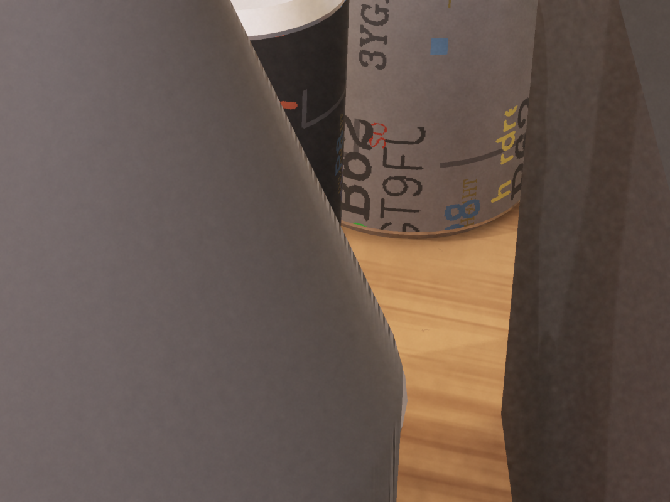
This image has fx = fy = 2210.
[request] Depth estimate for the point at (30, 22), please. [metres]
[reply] 0.217
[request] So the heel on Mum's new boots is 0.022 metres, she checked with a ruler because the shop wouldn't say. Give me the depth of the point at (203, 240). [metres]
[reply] 0.227
